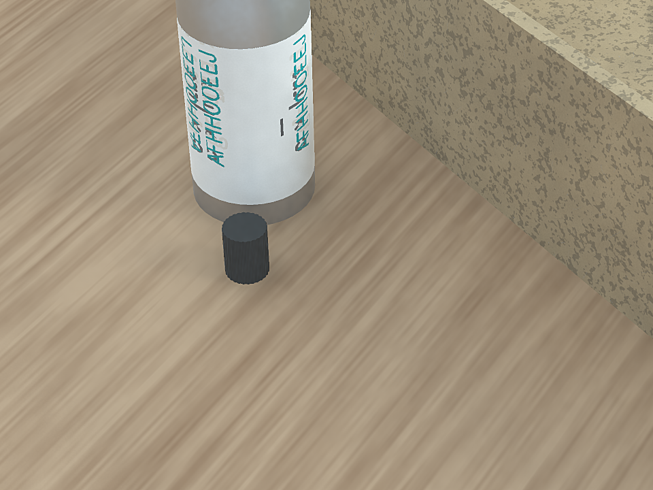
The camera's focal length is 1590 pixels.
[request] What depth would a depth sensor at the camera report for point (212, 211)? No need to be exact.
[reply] Point (212, 211) is at a depth of 0.84 m.
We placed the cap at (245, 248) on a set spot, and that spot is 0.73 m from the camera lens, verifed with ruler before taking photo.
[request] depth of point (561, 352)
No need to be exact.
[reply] Point (561, 352) sits 0.71 m from the camera.
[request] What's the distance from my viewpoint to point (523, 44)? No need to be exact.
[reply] Point (523, 44) is at a depth of 0.71 m.
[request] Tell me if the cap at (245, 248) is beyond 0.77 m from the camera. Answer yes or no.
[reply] No
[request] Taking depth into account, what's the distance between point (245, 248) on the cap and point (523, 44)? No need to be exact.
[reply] The Euclidean distance from point (245, 248) on the cap to point (523, 44) measures 0.16 m.
